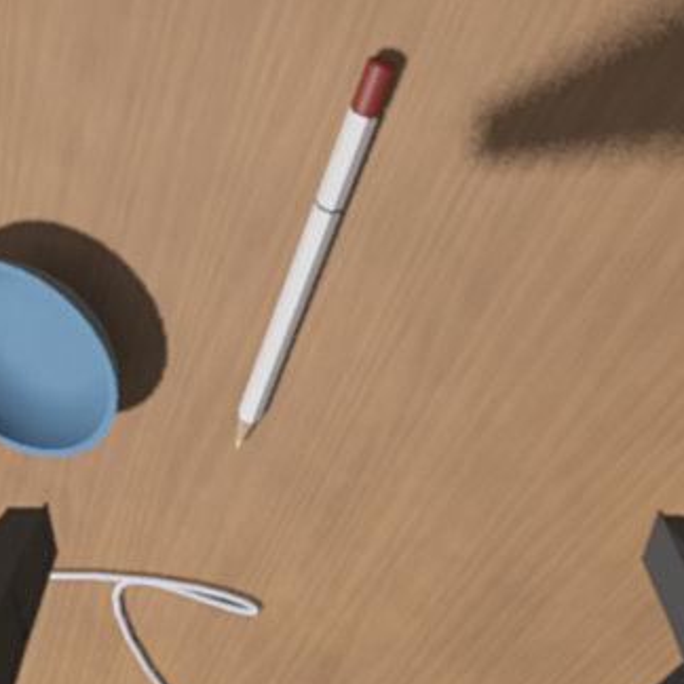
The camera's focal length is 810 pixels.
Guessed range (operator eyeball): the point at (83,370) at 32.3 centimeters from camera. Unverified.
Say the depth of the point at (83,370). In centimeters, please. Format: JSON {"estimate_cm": 29.8}
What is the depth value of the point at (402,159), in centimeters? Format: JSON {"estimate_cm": 22.7}
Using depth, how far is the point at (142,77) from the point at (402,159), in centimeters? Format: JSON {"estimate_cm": 8.1}
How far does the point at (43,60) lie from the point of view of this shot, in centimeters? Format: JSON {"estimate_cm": 24.1}
